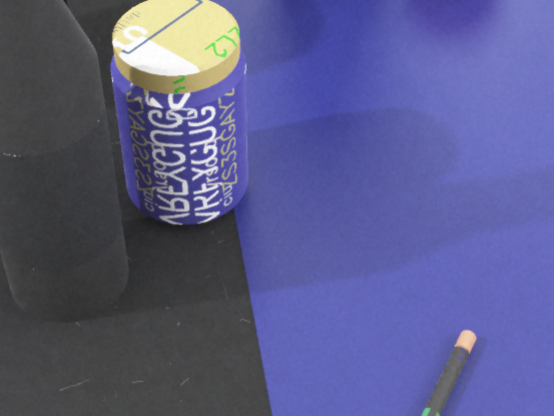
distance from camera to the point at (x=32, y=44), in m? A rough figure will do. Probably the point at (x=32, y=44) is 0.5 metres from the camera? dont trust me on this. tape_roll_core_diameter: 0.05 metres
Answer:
About 0.44 metres
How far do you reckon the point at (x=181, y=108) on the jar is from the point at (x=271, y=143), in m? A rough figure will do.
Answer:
About 0.12 metres
